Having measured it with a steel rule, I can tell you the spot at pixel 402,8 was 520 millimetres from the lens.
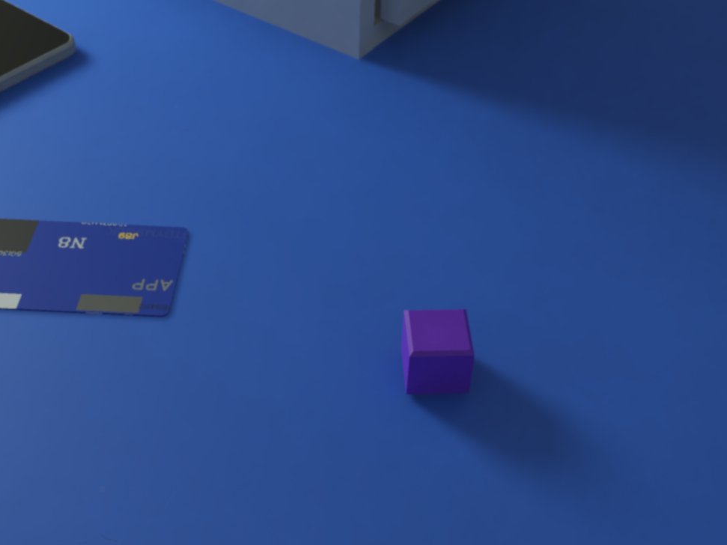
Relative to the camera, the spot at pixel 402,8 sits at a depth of 520 millimetres.
